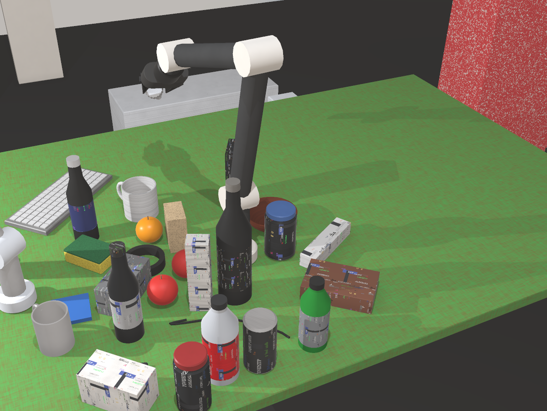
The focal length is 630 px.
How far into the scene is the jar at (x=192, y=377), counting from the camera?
approx. 108.9 centimeters

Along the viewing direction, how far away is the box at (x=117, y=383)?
approx. 111.9 centimeters

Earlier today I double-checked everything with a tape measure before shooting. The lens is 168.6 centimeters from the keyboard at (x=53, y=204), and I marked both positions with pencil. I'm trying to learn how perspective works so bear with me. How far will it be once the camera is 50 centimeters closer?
118.6 centimeters

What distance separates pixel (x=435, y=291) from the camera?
approx. 145.1 centimeters

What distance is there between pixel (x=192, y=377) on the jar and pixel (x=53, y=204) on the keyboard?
approx. 80.6 centimeters

